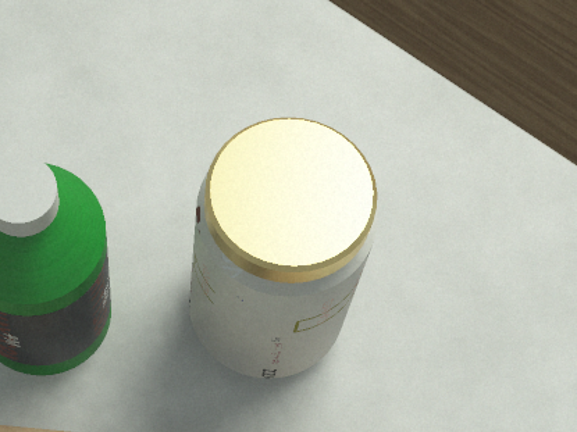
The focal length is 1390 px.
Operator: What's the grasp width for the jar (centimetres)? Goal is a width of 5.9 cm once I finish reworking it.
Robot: roughly 7.2 centimetres
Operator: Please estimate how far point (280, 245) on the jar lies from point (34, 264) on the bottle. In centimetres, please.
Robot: roughly 10.1 centimetres
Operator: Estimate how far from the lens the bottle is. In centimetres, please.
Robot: roughly 56.9 centimetres
